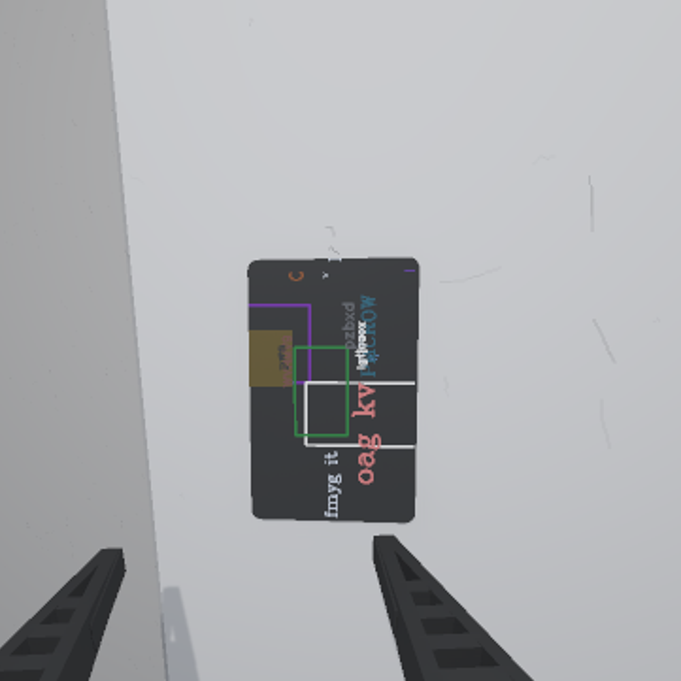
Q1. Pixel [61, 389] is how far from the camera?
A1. Depth: 105.6 cm.

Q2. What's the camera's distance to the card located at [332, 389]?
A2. Looks like 16.9 cm.

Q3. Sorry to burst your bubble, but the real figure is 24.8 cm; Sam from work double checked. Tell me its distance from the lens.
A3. Using the given value, 24.8 cm.

